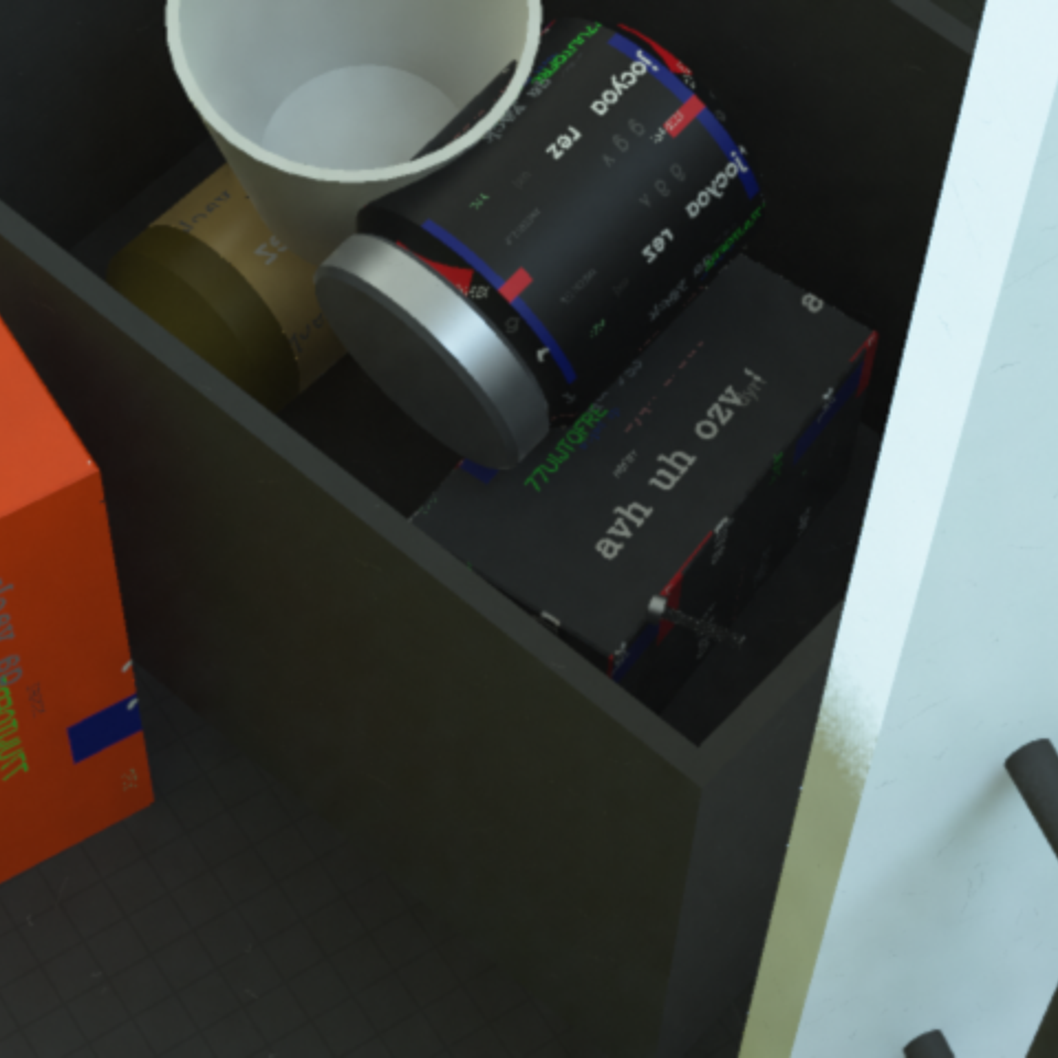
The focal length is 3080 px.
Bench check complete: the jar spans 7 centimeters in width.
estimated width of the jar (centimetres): 7
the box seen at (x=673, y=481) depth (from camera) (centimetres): 83
